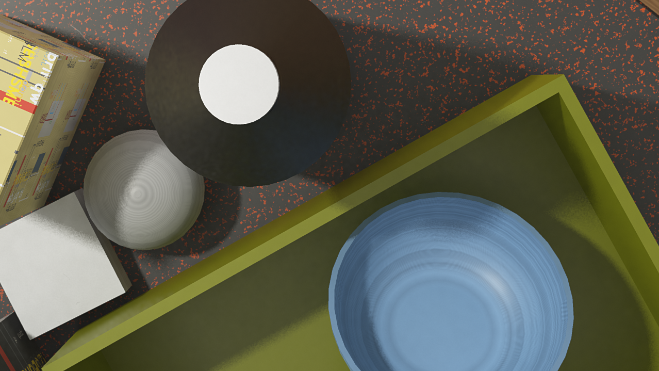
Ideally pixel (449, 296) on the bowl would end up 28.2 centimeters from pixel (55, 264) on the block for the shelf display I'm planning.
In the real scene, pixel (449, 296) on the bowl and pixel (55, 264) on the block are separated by 22 centimeters, point to point.
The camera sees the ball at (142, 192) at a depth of 84.2 centimeters.
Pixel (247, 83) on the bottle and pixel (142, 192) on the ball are 26 centimeters apart.
